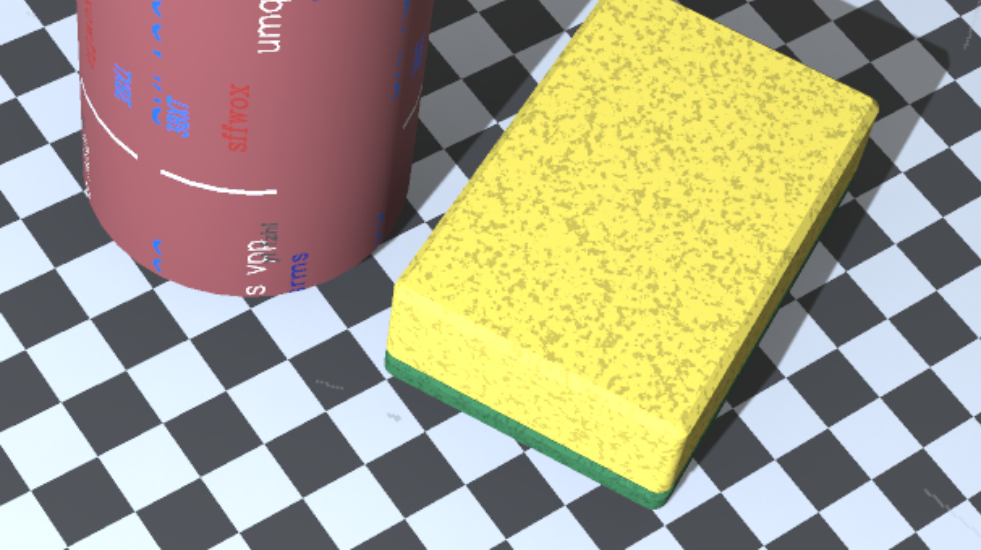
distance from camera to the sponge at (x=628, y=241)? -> about 20.2 in
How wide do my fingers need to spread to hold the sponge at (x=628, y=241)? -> about 2.7 in
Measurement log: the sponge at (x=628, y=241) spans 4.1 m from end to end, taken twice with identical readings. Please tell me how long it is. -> I think there's been a mix-up: it looks like 4.1 in, not 4.1 m.
